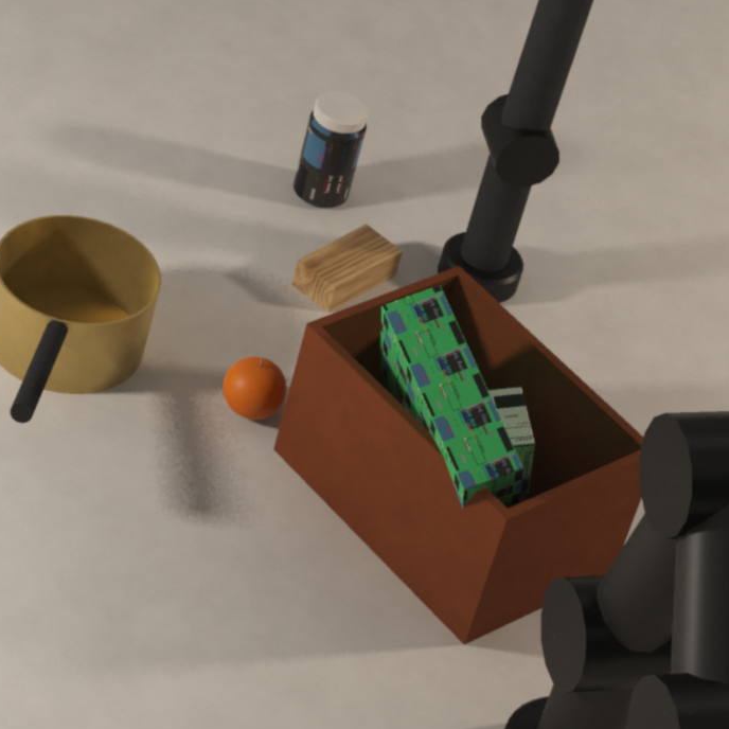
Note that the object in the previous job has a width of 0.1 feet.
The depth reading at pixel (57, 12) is 11.5 feet.
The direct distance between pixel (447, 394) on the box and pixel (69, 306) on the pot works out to 1.6 feet.
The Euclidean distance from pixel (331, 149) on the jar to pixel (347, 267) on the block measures 0.5 feet.
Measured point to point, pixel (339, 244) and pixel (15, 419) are 1.8 feet apart.
